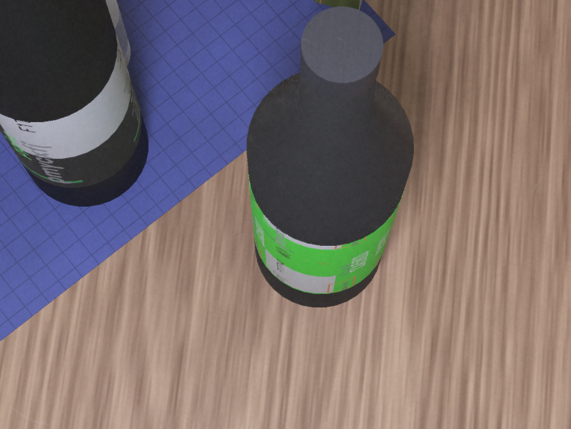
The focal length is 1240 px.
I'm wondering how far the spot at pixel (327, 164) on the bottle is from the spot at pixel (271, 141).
3.1 centimeters
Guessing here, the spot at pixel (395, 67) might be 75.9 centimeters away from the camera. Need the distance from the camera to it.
Close to 77.3 centimeters.
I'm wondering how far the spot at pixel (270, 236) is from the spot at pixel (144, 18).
Around 22.7 centimeters.
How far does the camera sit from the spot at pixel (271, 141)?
Depth: 53.7 centimeters.
